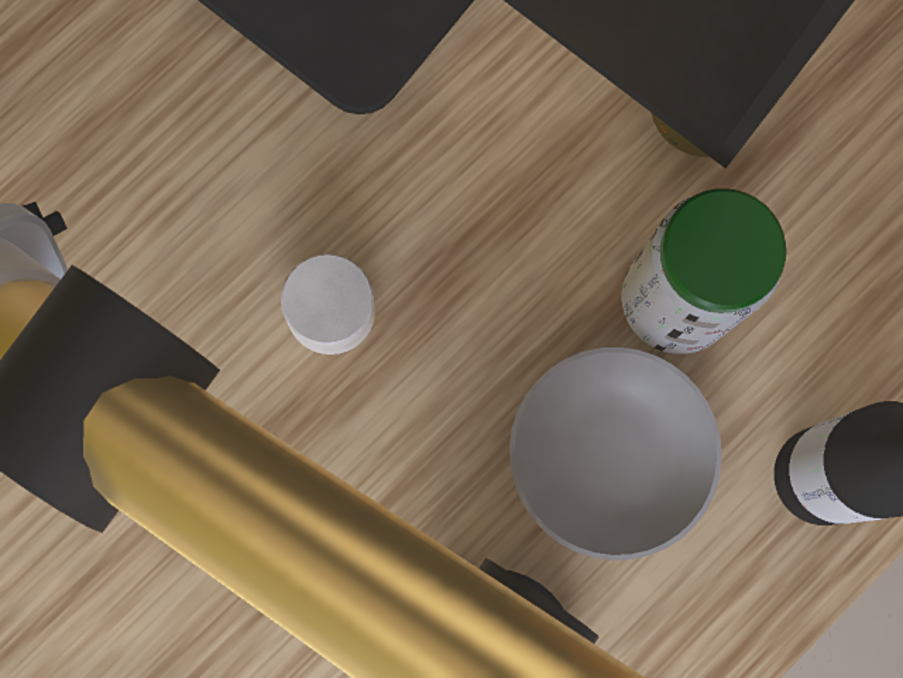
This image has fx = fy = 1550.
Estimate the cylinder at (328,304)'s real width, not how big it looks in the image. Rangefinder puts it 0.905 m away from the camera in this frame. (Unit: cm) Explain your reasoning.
Depth ≈ 90.5 cm (as stated)
Edges: (288, 323), (370, 282)
Apparent size = √((370 - 288)² + (323 - 282)²) = 92 px
Physical size = depth · apparent size / focal length = 90.5 · 92 / 1550 = 5.4 cm
